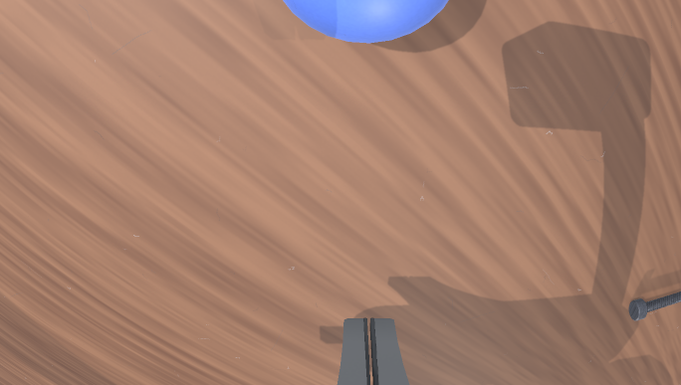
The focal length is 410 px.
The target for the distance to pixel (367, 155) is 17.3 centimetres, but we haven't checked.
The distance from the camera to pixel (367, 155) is 13.1 centimetres.
